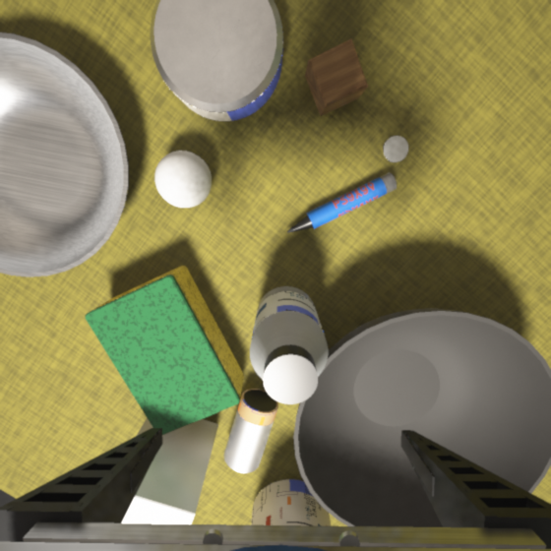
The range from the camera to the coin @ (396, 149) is 25.4 cm.
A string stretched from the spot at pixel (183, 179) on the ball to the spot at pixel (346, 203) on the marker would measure 11.9 cm.
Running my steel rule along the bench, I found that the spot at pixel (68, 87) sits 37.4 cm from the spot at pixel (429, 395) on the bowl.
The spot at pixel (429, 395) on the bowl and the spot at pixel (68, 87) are 37.4 cm apart.
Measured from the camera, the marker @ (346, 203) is 25.2 cm away.
